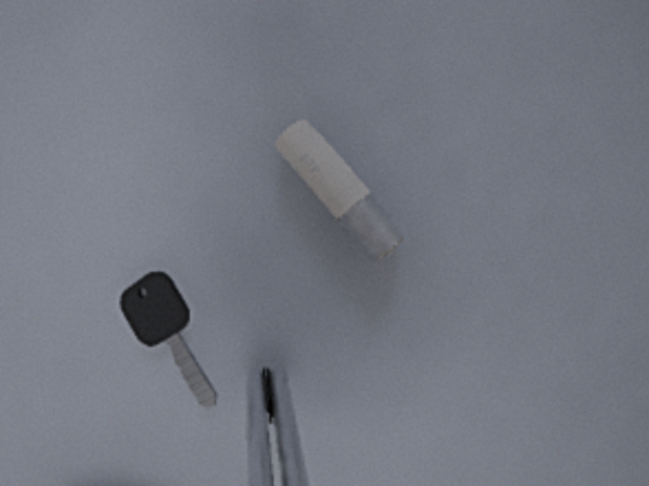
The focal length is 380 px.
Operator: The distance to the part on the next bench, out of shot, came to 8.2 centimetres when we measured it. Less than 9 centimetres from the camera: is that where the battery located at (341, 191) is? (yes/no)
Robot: No.
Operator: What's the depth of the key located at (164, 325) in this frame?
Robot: 13 centimetres.
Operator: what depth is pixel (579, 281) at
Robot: 13 centimetres.
